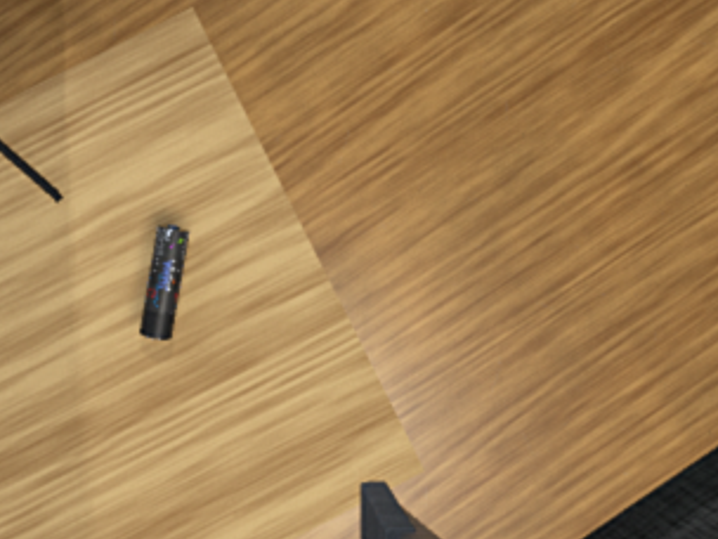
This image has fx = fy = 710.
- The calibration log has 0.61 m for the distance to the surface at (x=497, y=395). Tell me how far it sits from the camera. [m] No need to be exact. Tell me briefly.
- 0.61 m, as you mentioned.
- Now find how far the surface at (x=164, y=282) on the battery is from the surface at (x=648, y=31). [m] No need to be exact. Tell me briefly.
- Straight line: 0.42 m.
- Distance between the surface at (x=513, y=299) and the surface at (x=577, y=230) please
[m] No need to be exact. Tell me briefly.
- Straight line: 0.07 m.
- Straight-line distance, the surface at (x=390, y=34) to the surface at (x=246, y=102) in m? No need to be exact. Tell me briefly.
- It comes to 0.12 m.
